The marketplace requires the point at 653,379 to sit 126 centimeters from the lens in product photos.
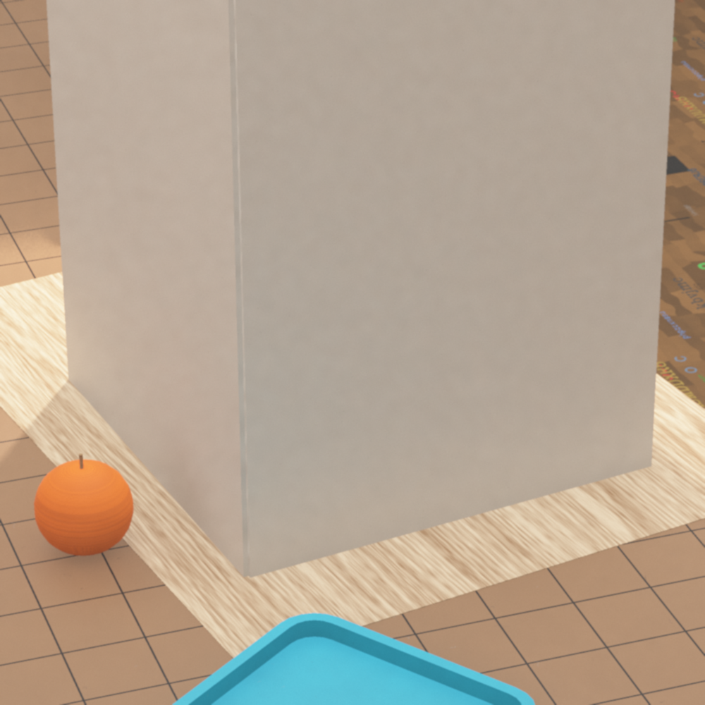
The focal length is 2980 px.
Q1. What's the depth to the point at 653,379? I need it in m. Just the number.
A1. 1.99

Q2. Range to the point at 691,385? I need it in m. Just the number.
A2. 3.5

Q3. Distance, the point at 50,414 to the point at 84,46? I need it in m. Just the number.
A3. 0.28

